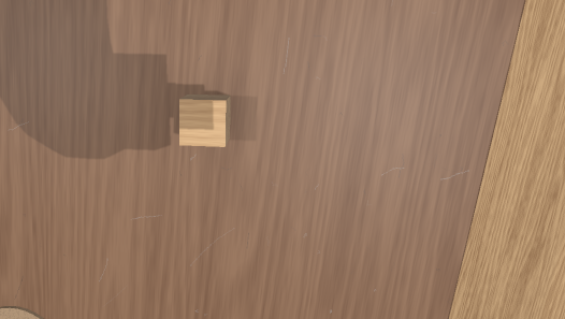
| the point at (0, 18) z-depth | 37.8 cm |
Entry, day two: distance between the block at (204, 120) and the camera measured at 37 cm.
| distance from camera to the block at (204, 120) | 37 cm |
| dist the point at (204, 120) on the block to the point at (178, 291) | 18.5 cm |
